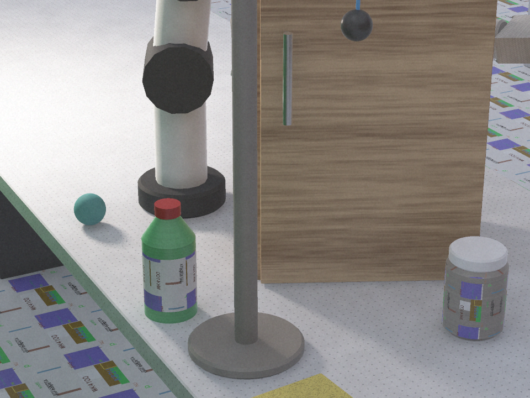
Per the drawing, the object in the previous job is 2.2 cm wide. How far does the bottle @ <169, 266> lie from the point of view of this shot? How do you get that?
Actual size ≈ 6.1 cm
Endpoints: (142, 261), (196, 260)
Size in the image = √((196 - 142)² + (261 - 260)²) = 54 px
Focal length ≈ 1300 px
Depth = focal length · actual size / size in the image = 1300 · 6.1 / 54 = 146.9 cm
